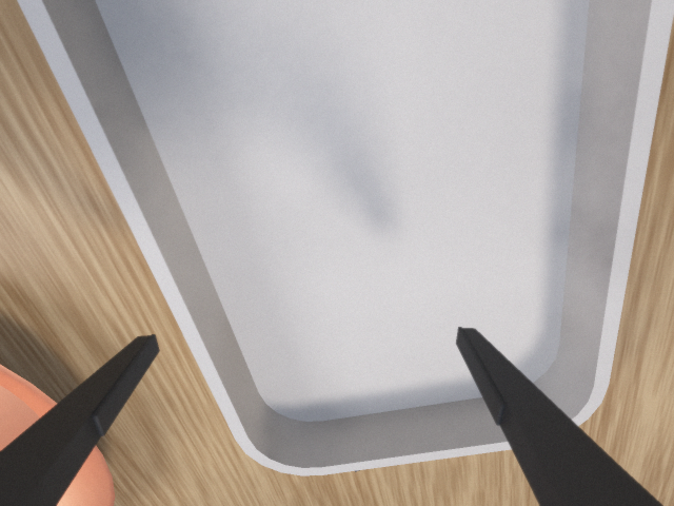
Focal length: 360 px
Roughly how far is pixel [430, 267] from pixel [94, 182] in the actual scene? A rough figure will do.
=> around 16 cm
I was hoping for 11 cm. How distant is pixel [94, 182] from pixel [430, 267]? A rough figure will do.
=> around 16 cm
